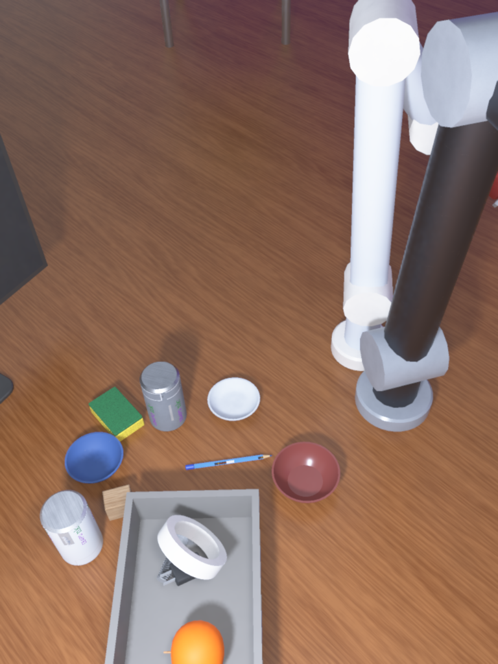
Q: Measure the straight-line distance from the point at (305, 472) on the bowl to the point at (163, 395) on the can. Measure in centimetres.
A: 26.6
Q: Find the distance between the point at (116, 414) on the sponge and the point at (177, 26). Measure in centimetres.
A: 161
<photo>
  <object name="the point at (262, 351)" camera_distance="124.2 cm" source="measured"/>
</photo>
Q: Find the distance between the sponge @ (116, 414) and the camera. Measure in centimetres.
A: 112.3
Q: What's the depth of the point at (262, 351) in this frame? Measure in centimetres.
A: 124.2
